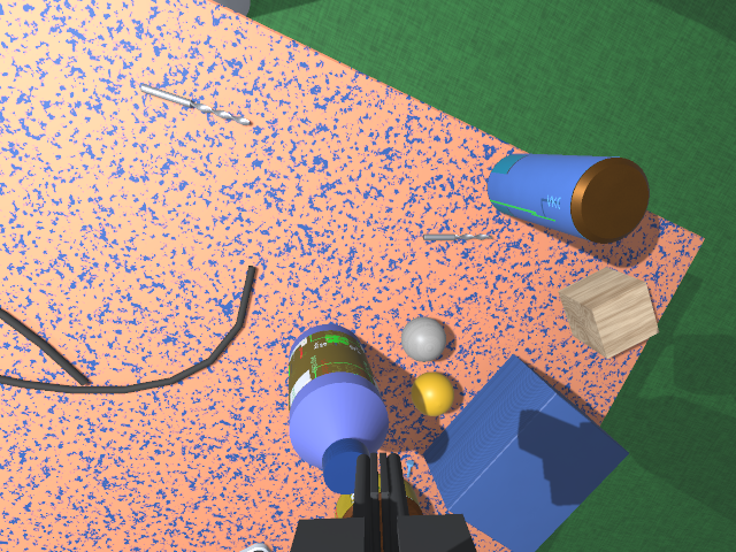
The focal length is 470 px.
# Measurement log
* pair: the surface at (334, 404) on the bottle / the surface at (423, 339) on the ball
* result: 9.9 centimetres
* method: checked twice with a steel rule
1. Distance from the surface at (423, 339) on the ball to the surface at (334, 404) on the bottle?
9.9 centimetres
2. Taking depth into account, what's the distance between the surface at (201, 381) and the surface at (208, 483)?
8.9 centimetres
